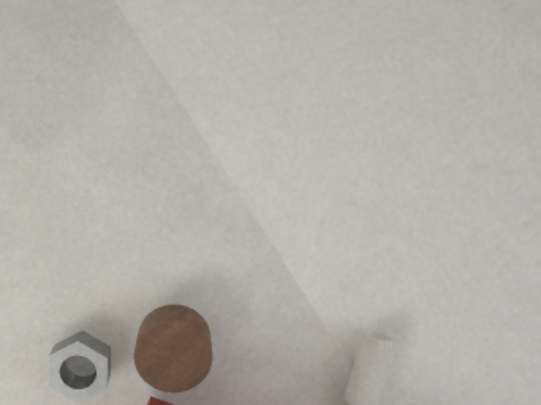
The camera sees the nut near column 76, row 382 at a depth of 27.7 centimetres.
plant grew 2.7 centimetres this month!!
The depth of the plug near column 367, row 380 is 28.5 centimetres.
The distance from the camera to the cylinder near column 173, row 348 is 26.6 centimetres.
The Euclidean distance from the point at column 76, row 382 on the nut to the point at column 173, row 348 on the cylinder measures 5.1 centimetres.
